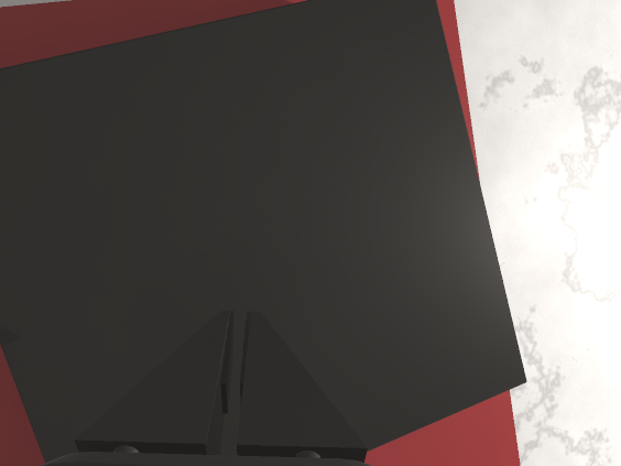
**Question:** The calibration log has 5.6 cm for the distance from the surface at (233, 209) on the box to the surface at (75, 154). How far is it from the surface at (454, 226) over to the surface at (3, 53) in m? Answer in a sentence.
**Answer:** It comes to 0.204 m.

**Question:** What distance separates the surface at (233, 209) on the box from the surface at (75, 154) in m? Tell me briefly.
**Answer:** Straight line: 0.056 m.

